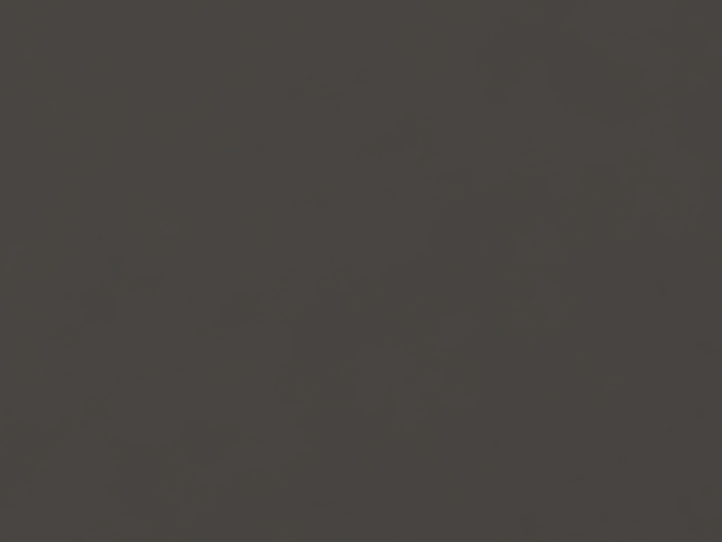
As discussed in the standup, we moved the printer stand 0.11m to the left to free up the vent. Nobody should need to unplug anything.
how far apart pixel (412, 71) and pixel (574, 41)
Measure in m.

0.11

